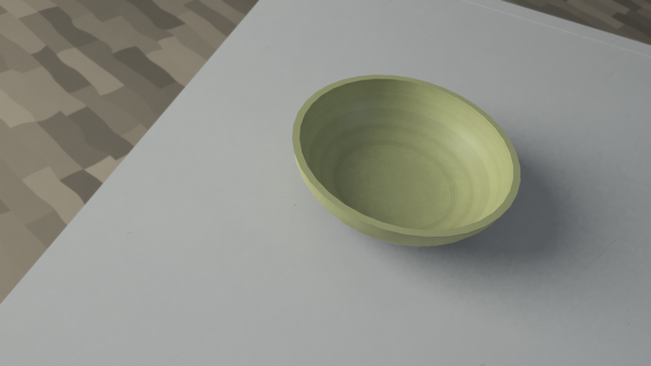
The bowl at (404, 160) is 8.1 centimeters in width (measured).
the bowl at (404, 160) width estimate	8.1 centimeters
